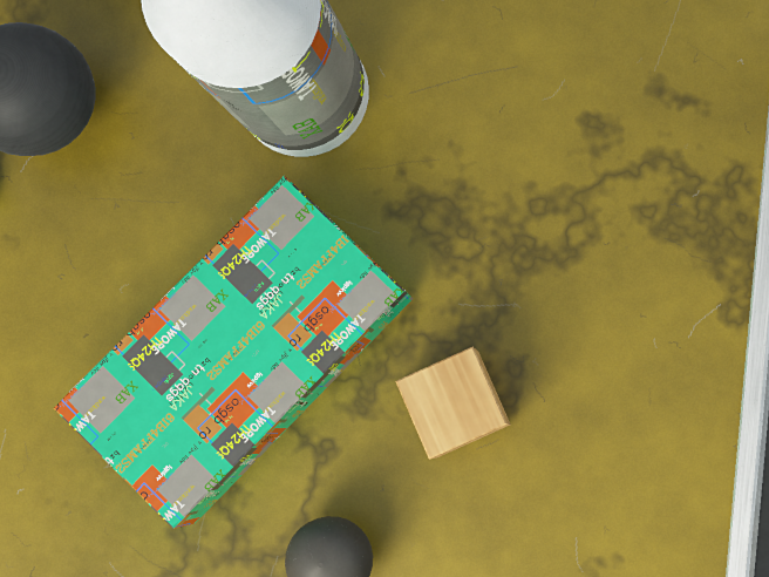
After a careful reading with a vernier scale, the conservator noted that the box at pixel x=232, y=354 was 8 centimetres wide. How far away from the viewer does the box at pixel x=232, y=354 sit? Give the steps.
Actual size: about 8.0 cm (from the question)
Edges: (168, 291), (297, 418)
Size in pixels = sqrt((297 - 168)^2 + (418 - 291)^2) = 181 px
Focal length: about 1210 px
Distance = focal length * actual size / size in pixels = 1210 * 8.0 / 181 = 53.5 cm
